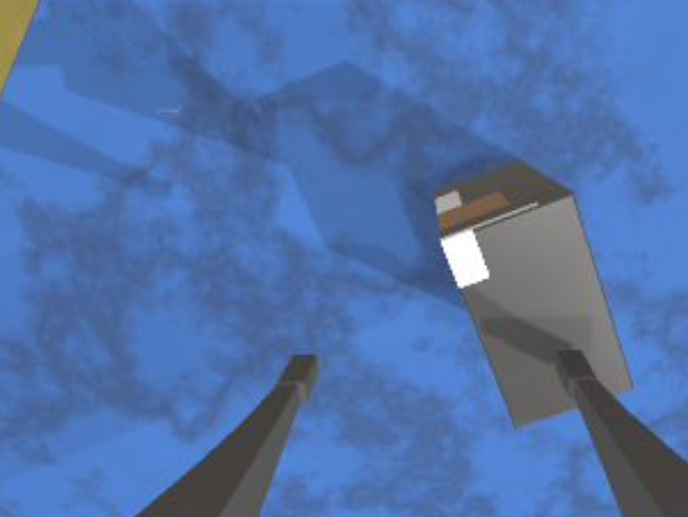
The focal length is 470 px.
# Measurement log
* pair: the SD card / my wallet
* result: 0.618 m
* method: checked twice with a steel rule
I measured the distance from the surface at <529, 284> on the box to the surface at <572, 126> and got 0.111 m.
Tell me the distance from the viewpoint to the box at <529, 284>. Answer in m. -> 0.15 m
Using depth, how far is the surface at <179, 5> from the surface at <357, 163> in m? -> 0.108 m
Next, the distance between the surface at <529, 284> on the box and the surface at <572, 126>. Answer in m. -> 0.111 m
